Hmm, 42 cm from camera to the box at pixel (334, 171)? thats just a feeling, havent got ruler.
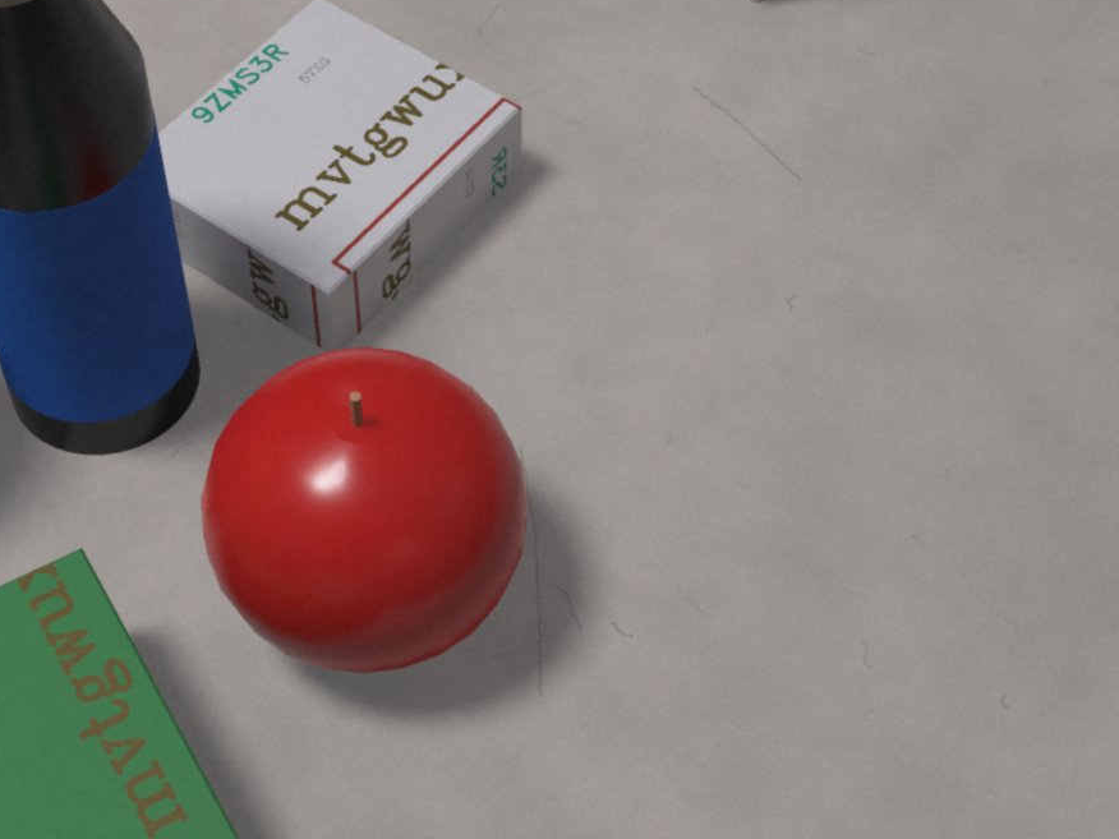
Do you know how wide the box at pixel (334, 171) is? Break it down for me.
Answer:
Distance ~ 57.5 cm
Opposite edges: (212, 279), (433, 59)
Apparent size = sqrt((433 - 212)**2 + (279 - 59)**2) = 312 px
Focal length ~ 2060 px
Real size = distance * apparent size / focal length = 57.5 * 312 / 2060 = 8.7 cm
